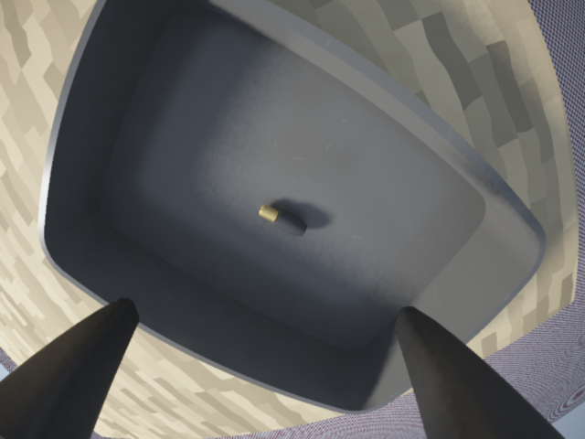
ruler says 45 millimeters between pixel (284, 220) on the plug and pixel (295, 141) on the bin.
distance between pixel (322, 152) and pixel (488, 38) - 129 millimeters.
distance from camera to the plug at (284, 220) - 165 millimeters.
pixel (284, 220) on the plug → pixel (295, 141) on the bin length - 45 millimeters.
